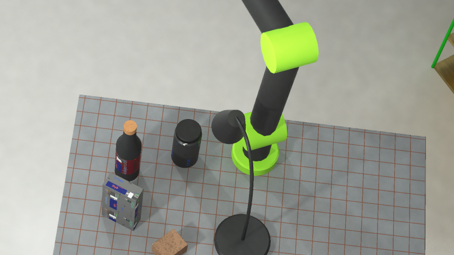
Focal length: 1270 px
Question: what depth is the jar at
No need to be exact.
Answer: Roughly 301 centimeters from the viewpoint.

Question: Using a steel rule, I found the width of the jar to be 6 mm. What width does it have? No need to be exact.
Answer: It looks closer to 6 centimeters, so I'd double-check that 6 mm.

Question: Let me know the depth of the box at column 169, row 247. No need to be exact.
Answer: Roughly 297 centimeters.

